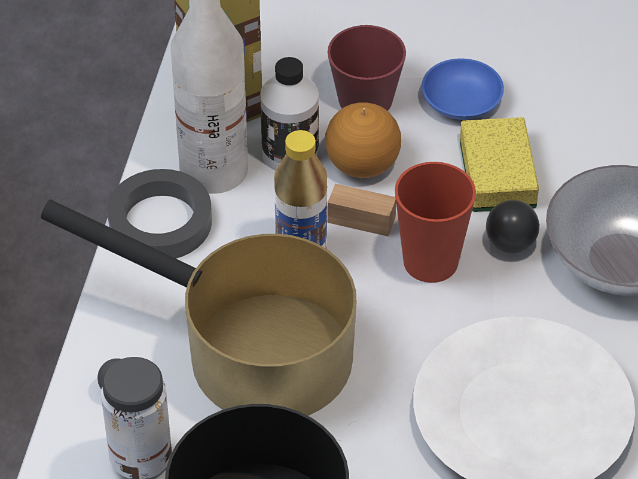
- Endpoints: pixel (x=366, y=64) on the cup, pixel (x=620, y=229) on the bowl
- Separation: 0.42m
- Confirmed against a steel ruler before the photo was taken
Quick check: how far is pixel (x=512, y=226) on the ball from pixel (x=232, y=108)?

Straight line: 0.38m.

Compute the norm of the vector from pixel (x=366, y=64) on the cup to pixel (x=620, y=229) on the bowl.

I'll go with the given 0.42m.

